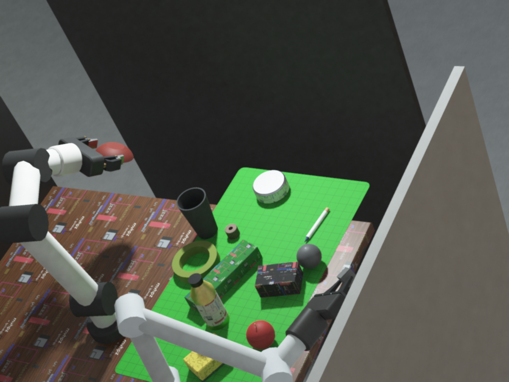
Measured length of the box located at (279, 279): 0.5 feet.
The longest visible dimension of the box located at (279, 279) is 0.5 feet.
